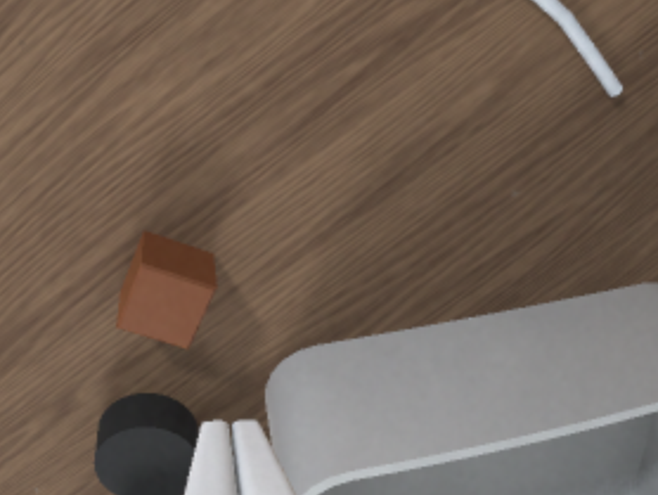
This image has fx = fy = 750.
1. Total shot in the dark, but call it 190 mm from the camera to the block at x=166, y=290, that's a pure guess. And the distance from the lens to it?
The block at x=166, y=290 sits 259 mm from the camera.
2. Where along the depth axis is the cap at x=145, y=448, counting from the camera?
The camera is separated from the cap at x=145, y=448 by 297 mm.
